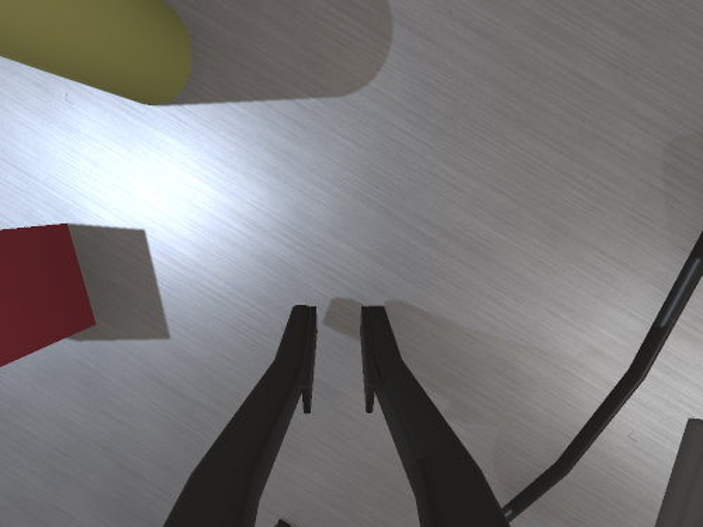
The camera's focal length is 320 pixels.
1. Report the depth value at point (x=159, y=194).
Around 9.7 cm.
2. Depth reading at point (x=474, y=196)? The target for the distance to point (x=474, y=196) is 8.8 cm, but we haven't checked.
8.4 cm or so.
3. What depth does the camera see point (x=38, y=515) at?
Close to 14.1 cm.
